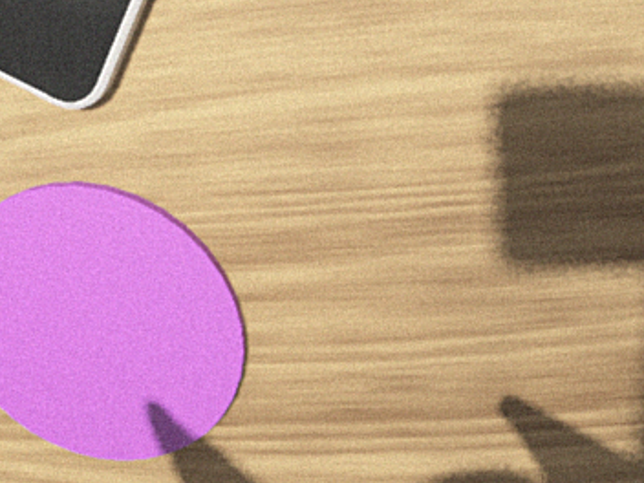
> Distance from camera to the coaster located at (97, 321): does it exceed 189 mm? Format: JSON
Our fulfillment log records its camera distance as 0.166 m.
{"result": false}
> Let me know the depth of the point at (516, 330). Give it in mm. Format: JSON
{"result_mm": 162}
